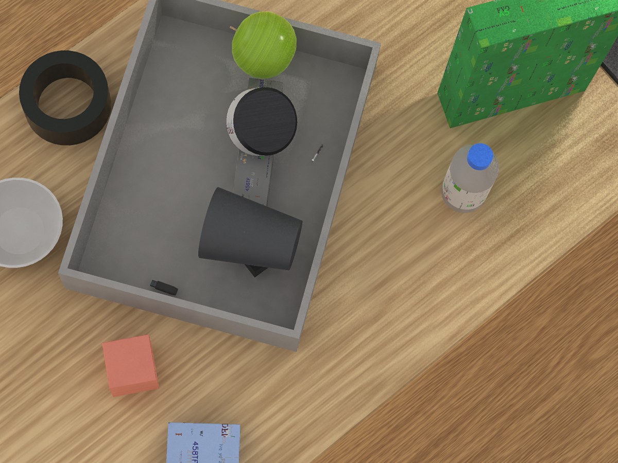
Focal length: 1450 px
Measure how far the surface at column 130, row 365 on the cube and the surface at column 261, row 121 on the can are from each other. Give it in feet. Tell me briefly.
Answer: Roughly 1.1 ft in a straight line.
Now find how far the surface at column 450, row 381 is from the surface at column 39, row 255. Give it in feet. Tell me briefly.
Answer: Around 3 ft.
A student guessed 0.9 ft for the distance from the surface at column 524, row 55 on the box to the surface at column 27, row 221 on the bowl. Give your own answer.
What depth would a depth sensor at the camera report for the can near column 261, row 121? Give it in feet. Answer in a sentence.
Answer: The can near column 261, row 121 sits about 5.9 ft away.
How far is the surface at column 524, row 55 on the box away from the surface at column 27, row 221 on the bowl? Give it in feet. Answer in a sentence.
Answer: My estimate is 2.1 ft.
